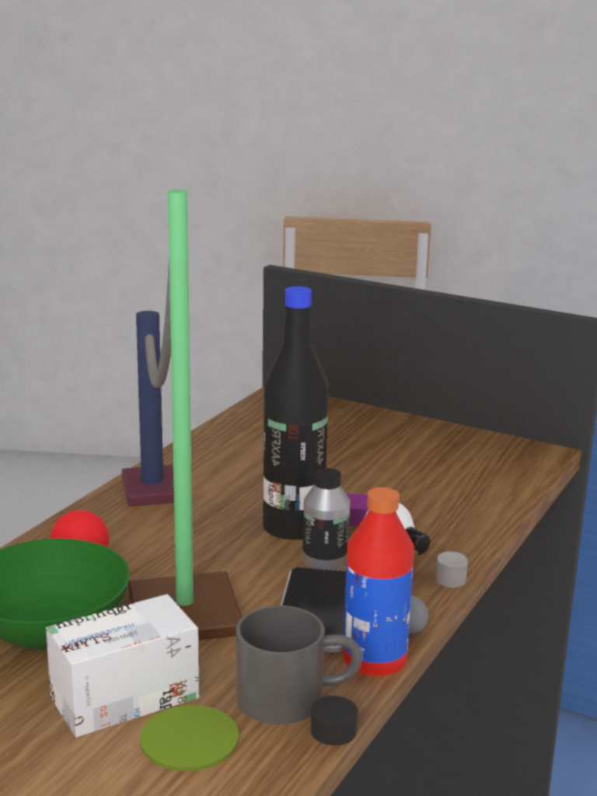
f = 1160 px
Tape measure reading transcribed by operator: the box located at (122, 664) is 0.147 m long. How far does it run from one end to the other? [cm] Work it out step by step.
Actual span = 14.7 cm (as stated)
No estimate is needed, so the answer is 14.7 cm.
